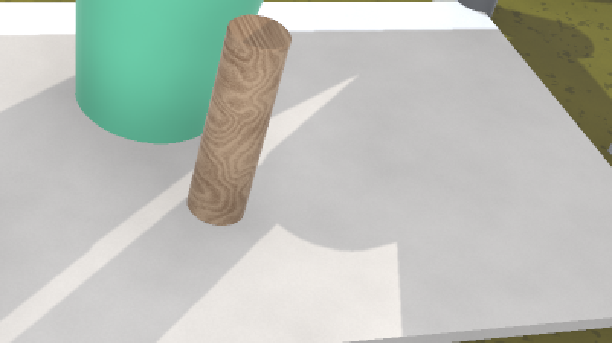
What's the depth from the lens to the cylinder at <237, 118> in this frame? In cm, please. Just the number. 42.8
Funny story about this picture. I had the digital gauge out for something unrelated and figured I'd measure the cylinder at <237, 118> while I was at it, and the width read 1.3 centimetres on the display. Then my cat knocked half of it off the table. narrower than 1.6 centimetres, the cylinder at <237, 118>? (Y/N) Y
